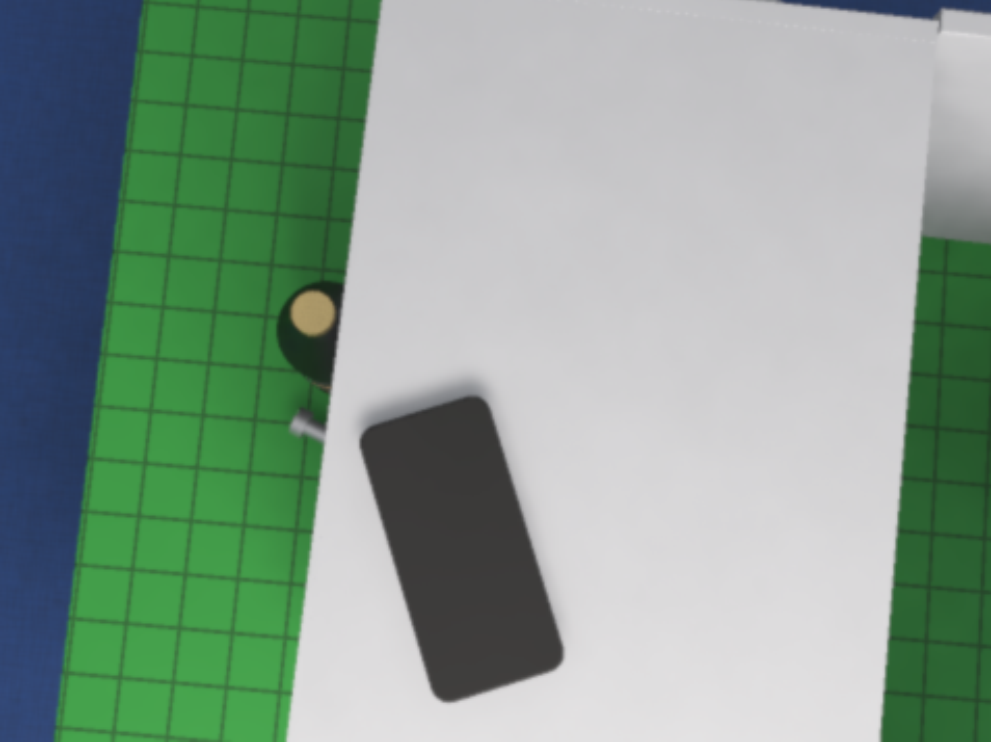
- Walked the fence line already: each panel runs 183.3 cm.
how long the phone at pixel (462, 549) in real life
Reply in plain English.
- The longest visible dimension of the phone at pixel (462, 549) is 14.8 cm.
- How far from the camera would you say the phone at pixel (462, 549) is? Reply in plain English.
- The camera sees the phone at pixel (462, 549) at a depth of 96.1 cm.
